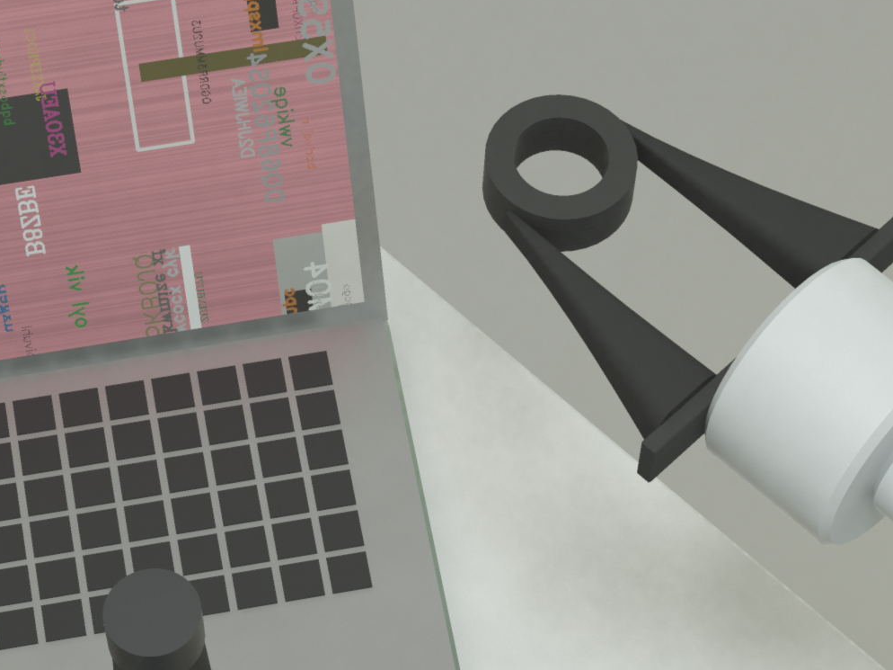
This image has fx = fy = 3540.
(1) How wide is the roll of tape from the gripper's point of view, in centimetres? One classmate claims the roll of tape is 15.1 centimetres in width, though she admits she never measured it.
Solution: 5
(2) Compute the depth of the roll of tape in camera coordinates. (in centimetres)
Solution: 119.7
